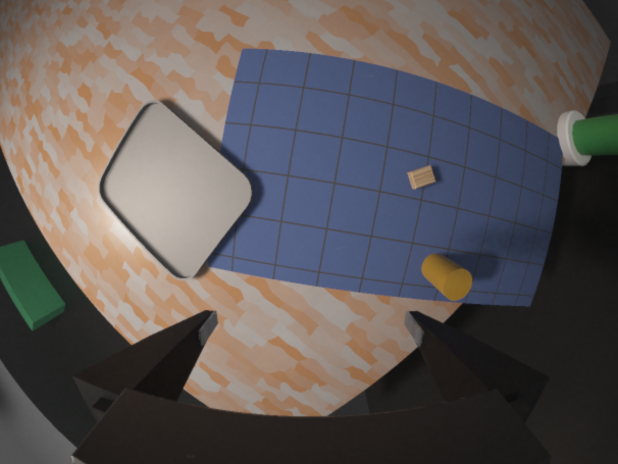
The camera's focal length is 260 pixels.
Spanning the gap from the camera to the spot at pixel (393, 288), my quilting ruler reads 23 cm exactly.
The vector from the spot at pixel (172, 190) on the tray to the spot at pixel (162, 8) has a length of 21.2 cm.
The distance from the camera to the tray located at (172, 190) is 21.7 cm.
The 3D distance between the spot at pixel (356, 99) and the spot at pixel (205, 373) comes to 32.3 cm.
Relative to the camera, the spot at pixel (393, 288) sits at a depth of 23 cm.
